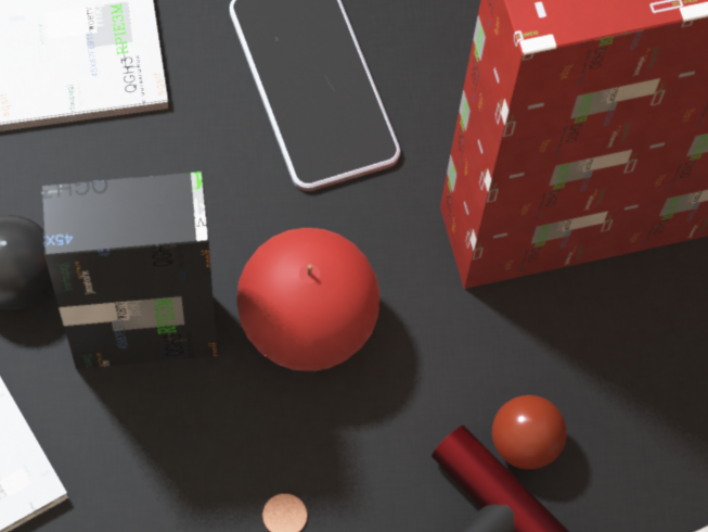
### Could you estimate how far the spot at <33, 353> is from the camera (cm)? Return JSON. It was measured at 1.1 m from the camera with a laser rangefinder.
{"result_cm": 110}

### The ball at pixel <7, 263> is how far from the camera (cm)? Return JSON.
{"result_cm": 106.5}

